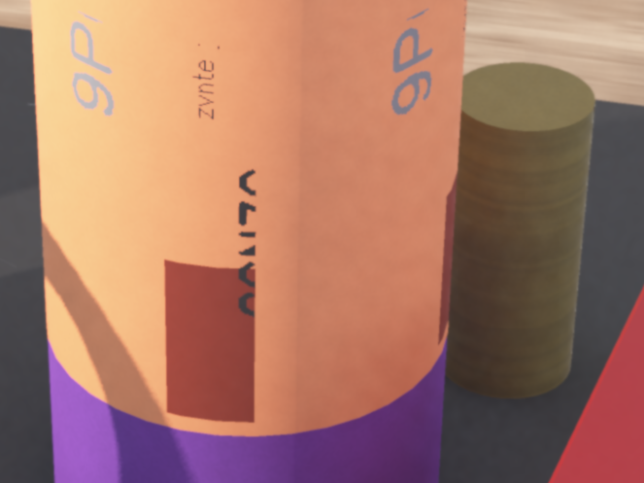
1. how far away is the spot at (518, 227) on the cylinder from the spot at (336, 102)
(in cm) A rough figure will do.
10 cm.
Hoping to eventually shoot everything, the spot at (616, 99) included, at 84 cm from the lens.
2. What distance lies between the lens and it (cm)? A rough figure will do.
90 cm.
